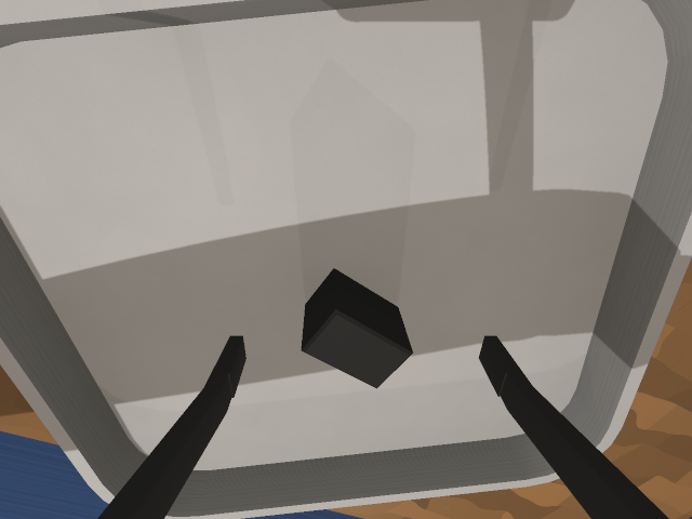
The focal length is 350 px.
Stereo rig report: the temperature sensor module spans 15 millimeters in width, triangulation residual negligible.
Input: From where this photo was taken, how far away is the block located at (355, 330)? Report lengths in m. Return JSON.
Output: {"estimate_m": 0.141}
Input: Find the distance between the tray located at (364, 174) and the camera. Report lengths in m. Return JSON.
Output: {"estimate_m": 0.15}
